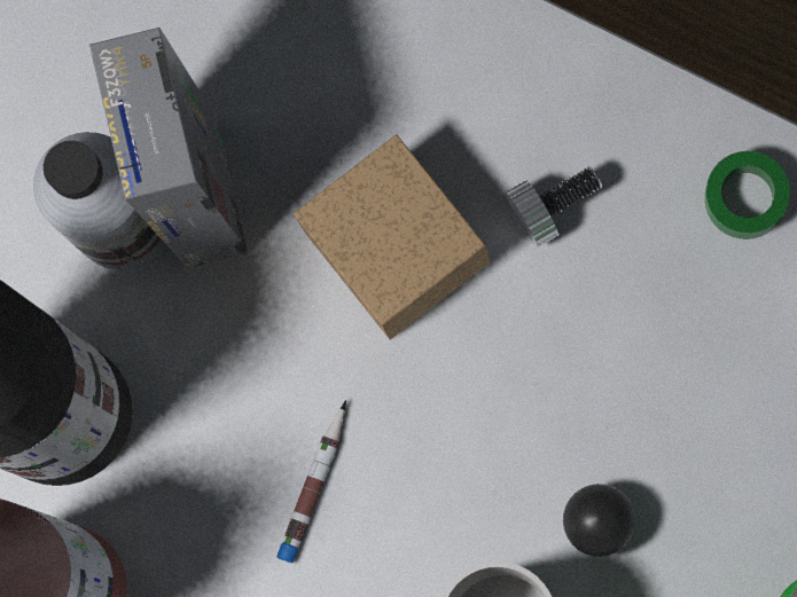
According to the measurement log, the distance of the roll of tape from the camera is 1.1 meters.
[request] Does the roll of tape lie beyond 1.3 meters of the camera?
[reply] No.
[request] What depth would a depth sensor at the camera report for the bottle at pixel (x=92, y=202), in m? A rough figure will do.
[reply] 1 meter from the camera.
